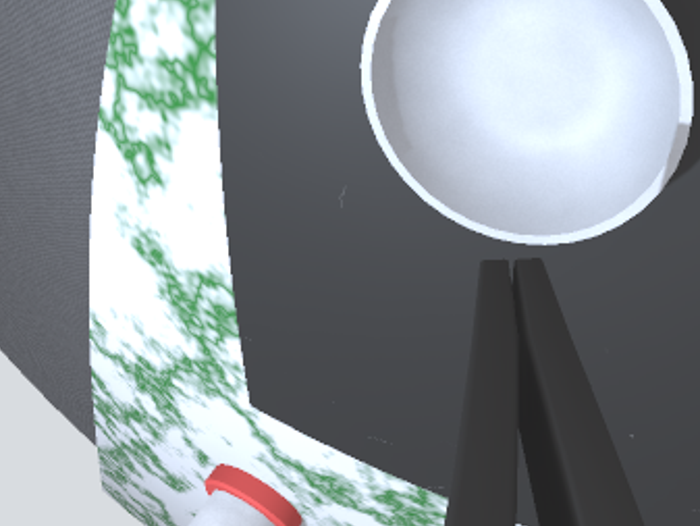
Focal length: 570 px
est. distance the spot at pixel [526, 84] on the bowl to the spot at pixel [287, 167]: 4.1 inches
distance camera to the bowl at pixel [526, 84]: 5.9 inches
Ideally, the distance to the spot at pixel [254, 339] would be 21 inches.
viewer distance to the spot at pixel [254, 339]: 12.3 inches
